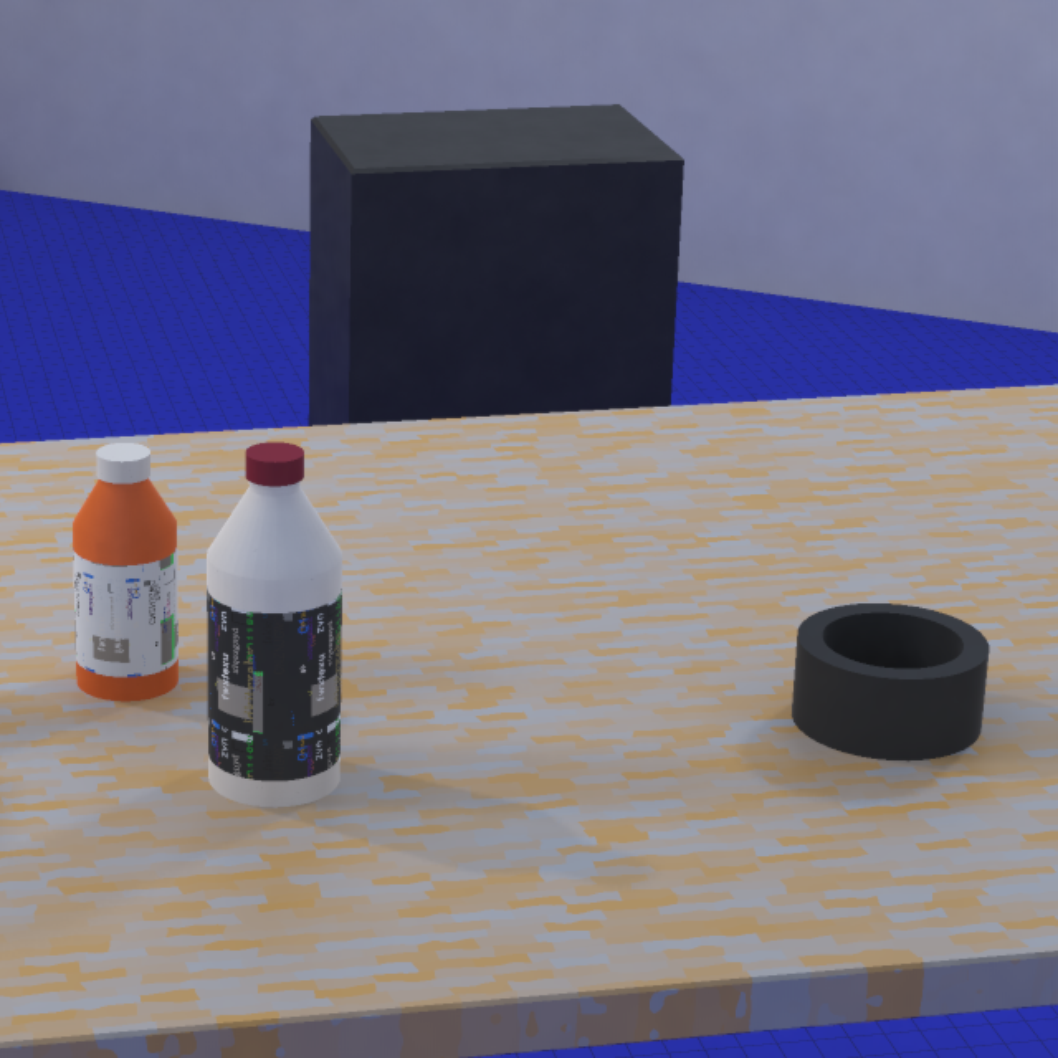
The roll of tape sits 1.56 metres from the camera.
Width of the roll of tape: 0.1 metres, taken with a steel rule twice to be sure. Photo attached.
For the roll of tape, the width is 0.1 metres.
